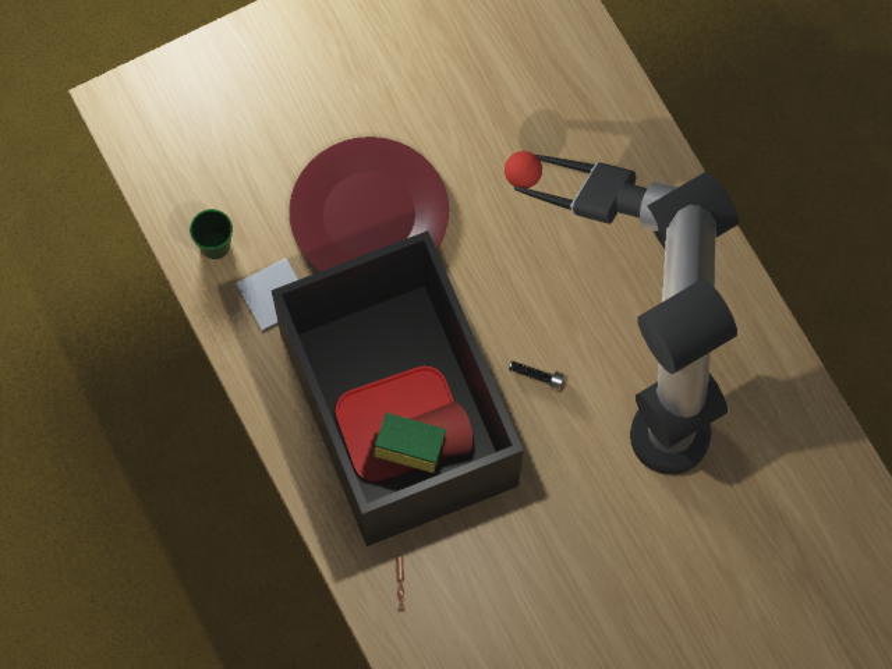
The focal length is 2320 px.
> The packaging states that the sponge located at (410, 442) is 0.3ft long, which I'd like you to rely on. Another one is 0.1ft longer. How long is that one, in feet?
0.4
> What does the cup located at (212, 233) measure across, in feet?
0.2
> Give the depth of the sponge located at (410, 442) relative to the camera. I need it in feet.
11.1
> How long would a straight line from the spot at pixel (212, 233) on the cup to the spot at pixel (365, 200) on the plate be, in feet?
0.8
